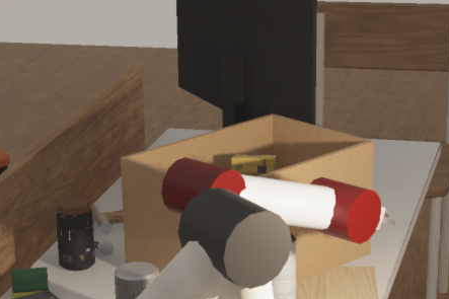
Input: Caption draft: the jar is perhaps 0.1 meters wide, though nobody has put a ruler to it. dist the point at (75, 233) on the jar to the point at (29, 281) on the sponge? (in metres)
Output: roughly 0.14 meters
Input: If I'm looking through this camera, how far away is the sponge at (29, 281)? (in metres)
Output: Around 2.44 meters.
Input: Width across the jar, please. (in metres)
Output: I'd put it at 0.07 meters.
